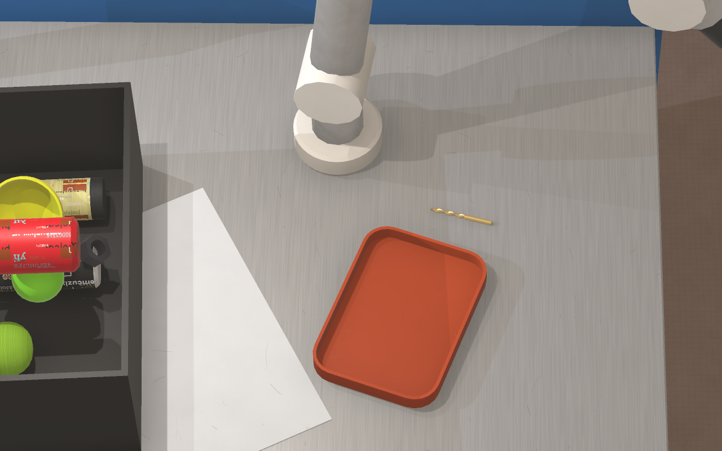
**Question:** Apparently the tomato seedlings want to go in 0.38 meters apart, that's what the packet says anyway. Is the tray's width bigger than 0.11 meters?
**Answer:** Yes

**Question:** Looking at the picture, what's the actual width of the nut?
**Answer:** 0.04 meters

